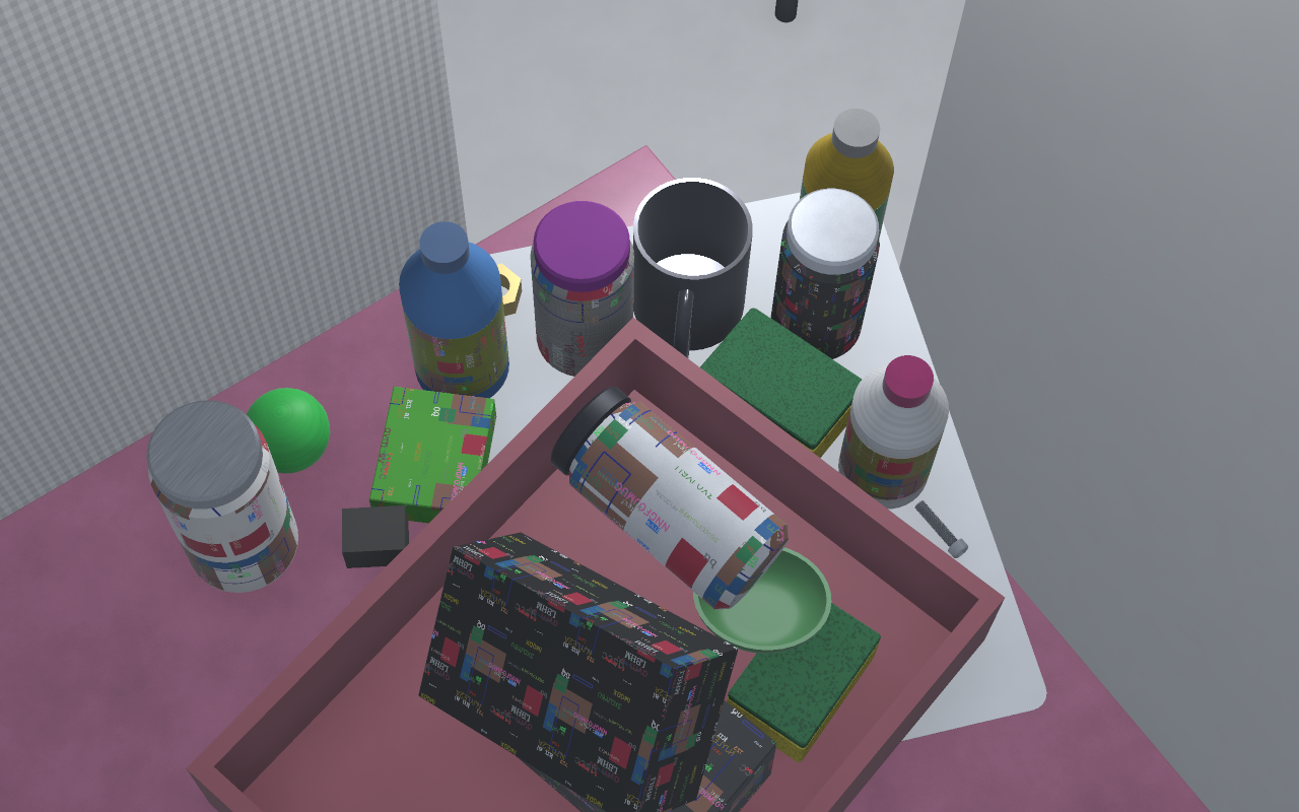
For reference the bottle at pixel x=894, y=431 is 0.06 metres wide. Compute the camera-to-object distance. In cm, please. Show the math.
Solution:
True size = 6.0 cm (your figure)
Endpoints: (849, 415), (939, 445)
Size in pixels = sqrt((939 - 849)^2 + (445 - 415)^2) = 95 px
Focal length: about 1960 px
Depth = focal length * true size / size in pixels = 1960 * 6.0 / 95 = 123.8 cm
